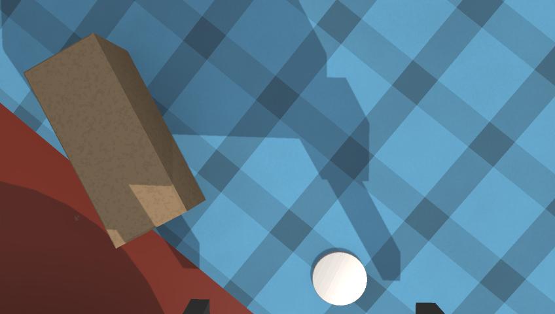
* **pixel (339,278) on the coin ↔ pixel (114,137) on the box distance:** 9.7 cm.
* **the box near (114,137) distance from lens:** 11.9 cm.
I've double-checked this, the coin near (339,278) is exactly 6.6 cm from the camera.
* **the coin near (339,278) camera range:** 6.6 cm.
